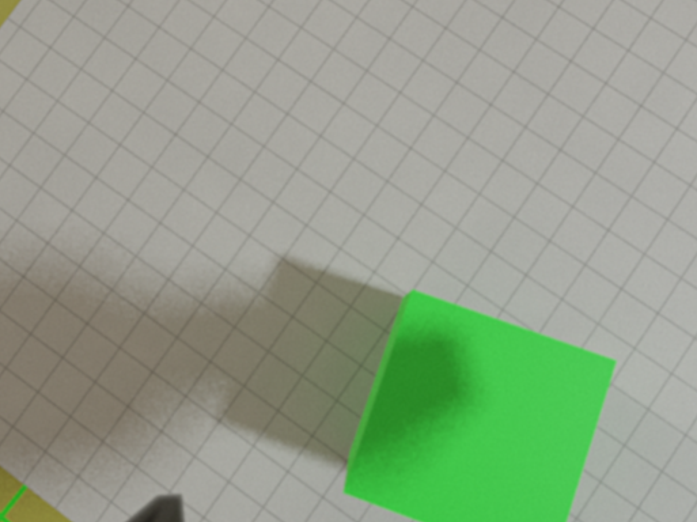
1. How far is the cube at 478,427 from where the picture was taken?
15.8 centimeters
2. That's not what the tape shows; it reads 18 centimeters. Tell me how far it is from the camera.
18 centimeters
